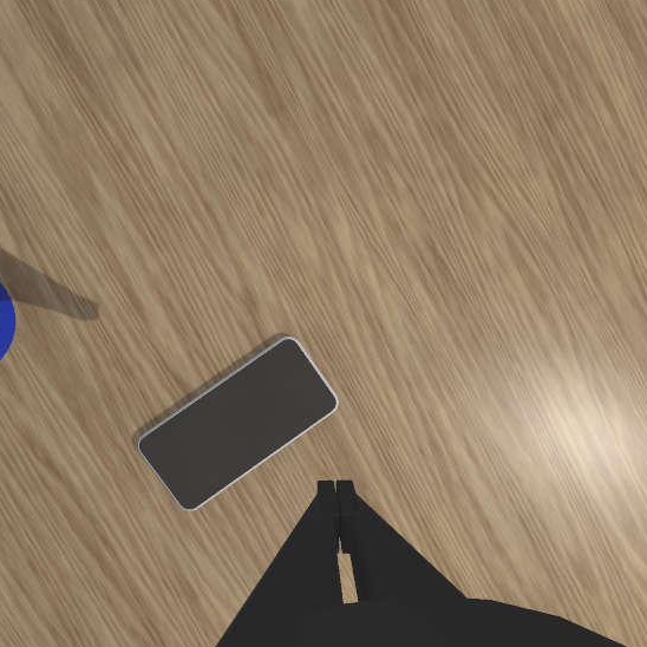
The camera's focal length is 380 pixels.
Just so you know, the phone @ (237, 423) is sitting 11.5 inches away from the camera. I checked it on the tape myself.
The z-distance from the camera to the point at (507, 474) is 12.5 inches.
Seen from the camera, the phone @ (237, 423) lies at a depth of 11.5 inches.
